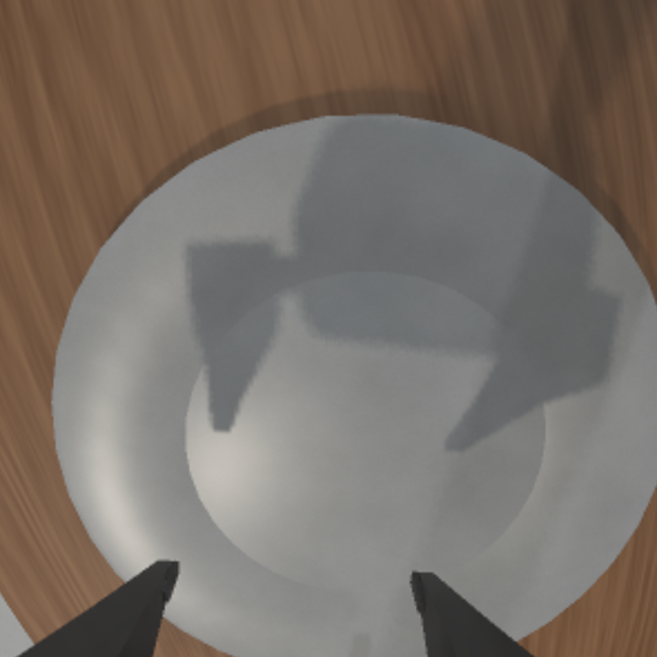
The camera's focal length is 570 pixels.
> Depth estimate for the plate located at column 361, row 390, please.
212 mm.
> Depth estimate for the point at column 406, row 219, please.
187 mm.
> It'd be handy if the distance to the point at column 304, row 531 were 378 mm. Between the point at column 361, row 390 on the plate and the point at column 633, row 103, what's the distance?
153 mm.
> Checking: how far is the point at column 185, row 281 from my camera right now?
194 mm.
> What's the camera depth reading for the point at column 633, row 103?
181 mm.
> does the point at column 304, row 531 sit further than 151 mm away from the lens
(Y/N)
Y.
